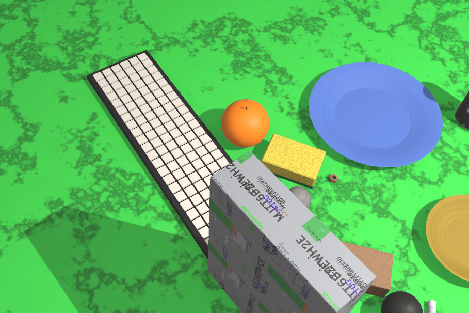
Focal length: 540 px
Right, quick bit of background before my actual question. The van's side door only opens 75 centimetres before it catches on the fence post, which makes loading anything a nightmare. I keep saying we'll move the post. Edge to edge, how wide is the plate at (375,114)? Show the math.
Distance ~ 97.4 cm
Edge pixels: (310, 93), (440, 136)
Size in pixels = sqrt((440 - 310)**2 + (136 - 93)**2) = 137 px
True size = distance * size in pixels / focal length = 97.4 * 137 / 540 = 24.7 cm
